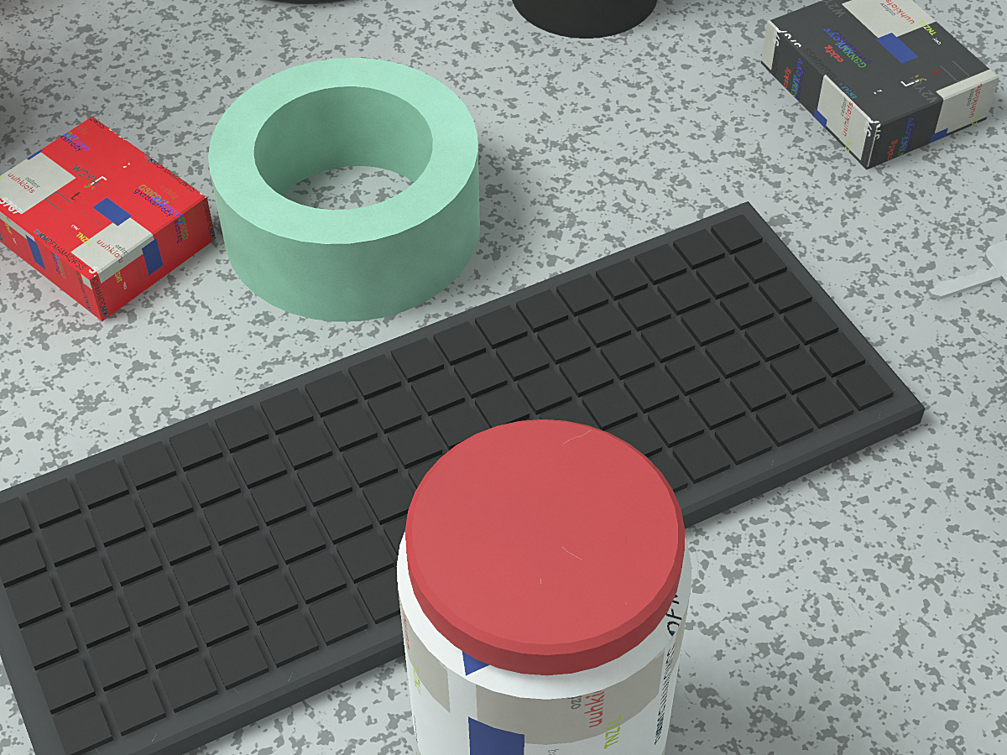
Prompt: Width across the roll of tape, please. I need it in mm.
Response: 110

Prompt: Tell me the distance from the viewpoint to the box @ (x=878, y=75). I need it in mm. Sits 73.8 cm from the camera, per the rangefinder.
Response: 738

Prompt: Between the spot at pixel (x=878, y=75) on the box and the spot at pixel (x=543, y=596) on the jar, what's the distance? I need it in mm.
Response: 404

